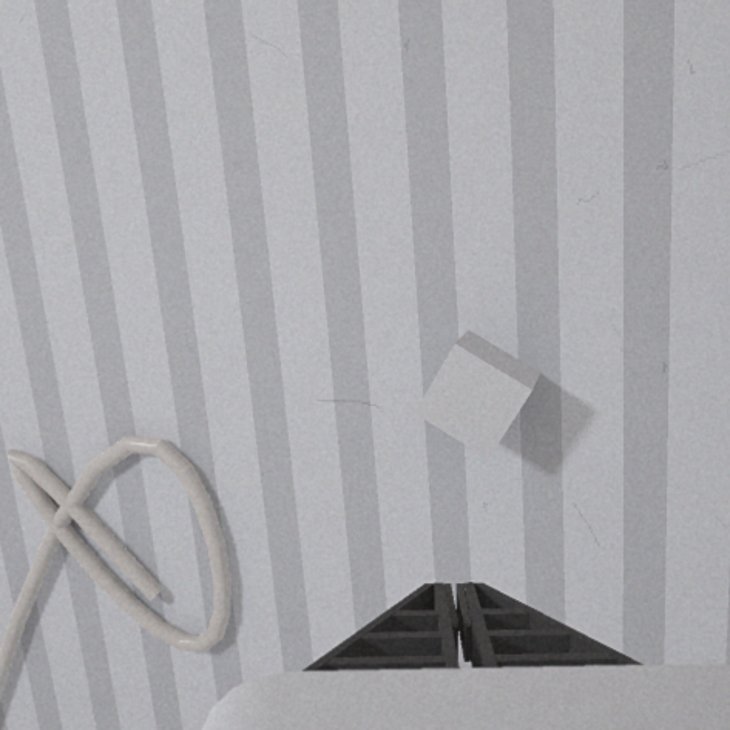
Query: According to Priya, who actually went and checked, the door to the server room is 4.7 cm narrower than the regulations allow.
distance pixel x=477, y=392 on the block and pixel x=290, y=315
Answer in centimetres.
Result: ~7 cm
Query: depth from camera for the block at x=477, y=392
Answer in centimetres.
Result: ~22 cm
